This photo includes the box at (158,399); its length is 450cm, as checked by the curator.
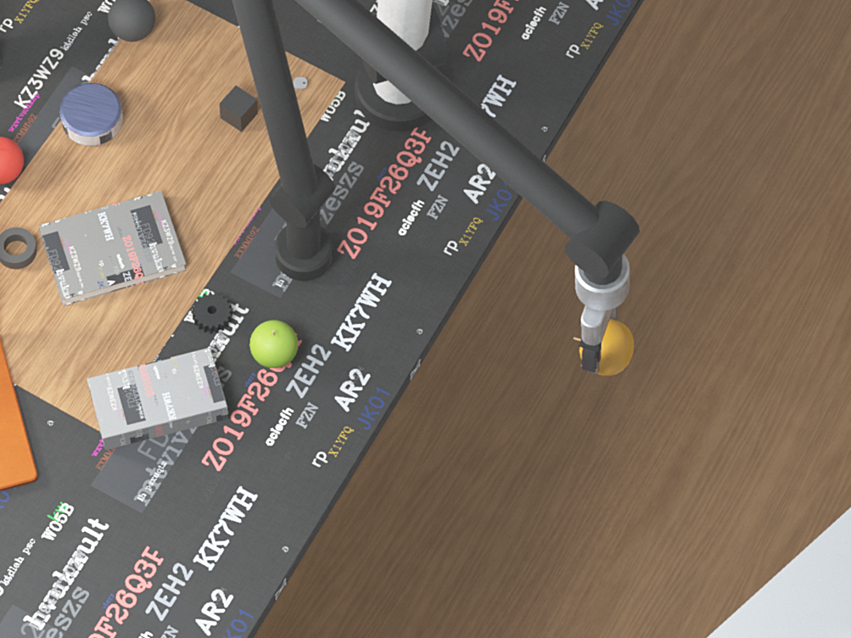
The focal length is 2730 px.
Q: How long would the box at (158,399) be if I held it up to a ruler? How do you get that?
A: 450cm can't be right, so I'll go by the picture.
Depth ≈ 356.4 cm
Edge pixels: (96, 414), (220, 382)
Size in pixels = sqrt((220 - 96)^2 + (414 - 382)^2) = 128 px
Physical size = depth * size in pixels / focal length = 356.4 * 128 / 2730 = 16.7 cm
